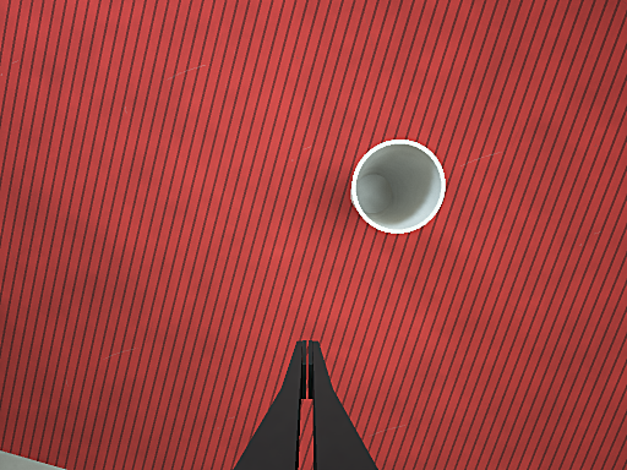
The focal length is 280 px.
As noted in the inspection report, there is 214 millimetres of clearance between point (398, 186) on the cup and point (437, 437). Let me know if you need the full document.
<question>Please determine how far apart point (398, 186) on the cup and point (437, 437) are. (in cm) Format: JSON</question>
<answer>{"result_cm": 21.4}</answer>
